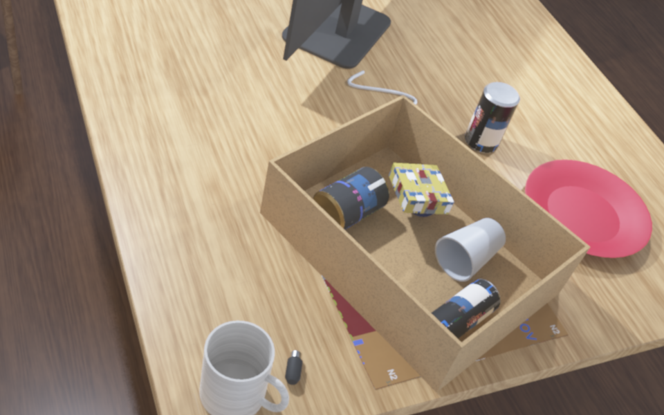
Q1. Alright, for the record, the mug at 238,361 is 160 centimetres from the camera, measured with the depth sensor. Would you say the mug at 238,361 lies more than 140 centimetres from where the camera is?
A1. yes

